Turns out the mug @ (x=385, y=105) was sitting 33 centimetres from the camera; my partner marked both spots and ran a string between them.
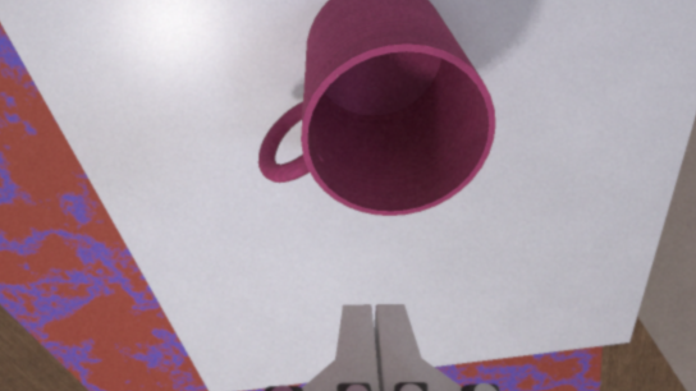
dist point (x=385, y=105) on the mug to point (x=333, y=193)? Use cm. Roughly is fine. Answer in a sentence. Between point (x=385, y=105) on the mug and point (x=333, y=193), the distance is 11 centimetres.
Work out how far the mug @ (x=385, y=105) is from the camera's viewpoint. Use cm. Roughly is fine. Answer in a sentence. The mug @ (x=385, y=105) has a depth from the camera of 33 centimetres.
